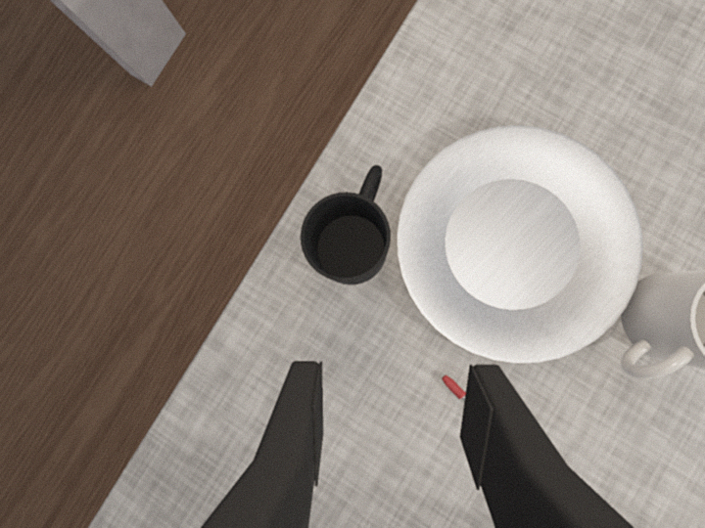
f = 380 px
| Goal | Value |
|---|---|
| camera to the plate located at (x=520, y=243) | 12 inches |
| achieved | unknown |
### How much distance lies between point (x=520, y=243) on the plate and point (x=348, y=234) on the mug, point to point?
about 6.4 inches

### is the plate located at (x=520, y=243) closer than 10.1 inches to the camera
nope

